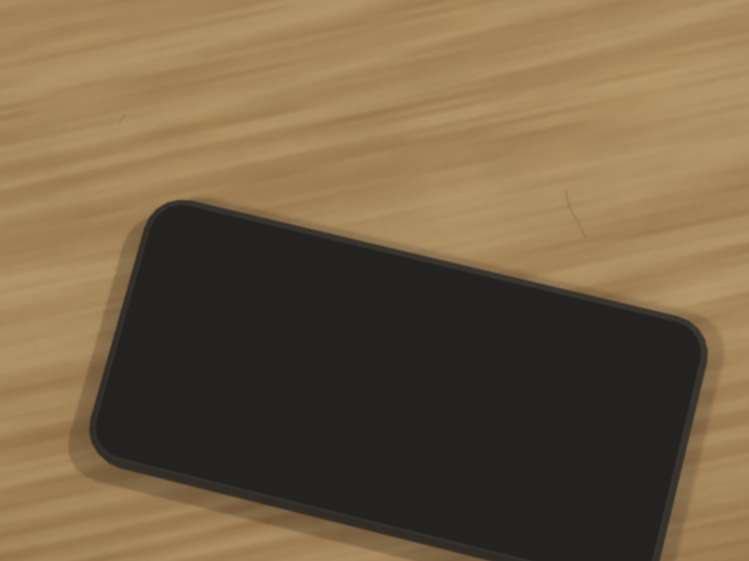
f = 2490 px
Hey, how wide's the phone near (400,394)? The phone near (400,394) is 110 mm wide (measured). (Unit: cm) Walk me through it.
True span ≈ 11.0 cm (given)
Answer: 11.0 cm
